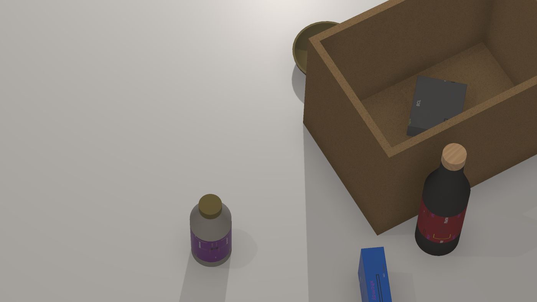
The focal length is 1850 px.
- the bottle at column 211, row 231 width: 0.05 metres
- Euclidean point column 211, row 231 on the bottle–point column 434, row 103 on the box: 0.39 metres
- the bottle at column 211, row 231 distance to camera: 2.39 metres
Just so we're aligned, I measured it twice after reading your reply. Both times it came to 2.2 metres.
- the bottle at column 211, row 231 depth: 2.2 metres
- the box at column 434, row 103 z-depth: 2.36 metres
